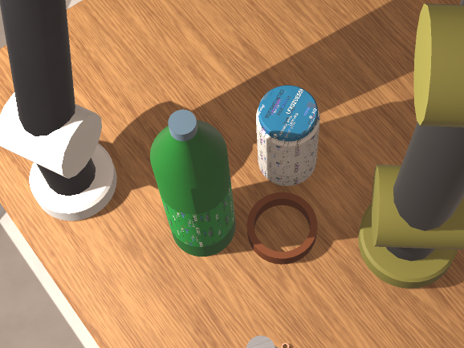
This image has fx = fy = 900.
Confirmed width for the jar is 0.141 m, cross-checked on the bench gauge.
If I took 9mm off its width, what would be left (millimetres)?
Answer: 132mm.
